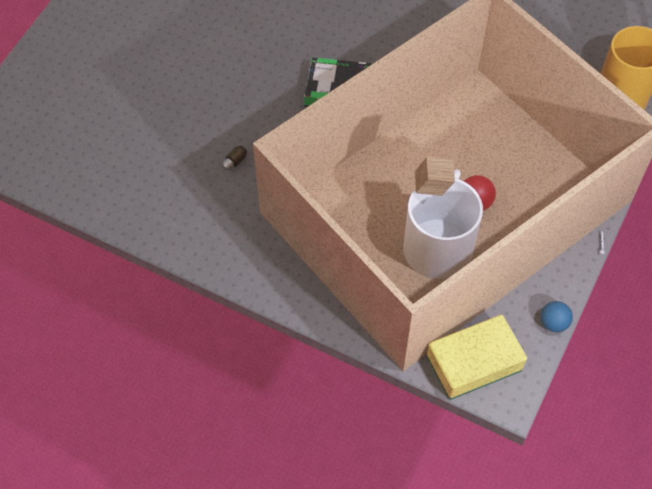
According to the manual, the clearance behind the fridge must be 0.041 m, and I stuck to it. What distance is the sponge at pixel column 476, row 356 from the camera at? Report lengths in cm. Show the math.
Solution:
Physical span: about 7.3 cm
Endpoints: (465, 329), (487, 384)
Apparent span = sqrt((487 - 465)^2 + (384 - 329)^2) = 59 px
Focal length: about 1100 px
Distance from the camera = focal length * physical span / apparent span = 1100 * 7.3 / 59 = 136.1 cm
